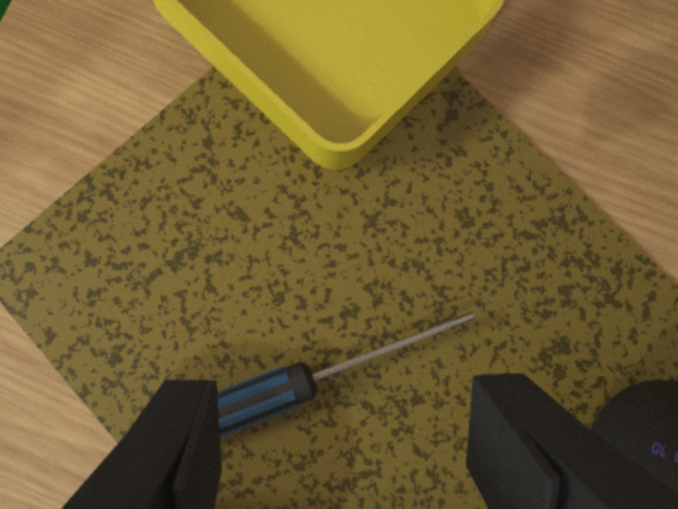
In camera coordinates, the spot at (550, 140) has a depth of 26 cm.
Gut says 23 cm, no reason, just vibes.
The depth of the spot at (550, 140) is 26 cm.
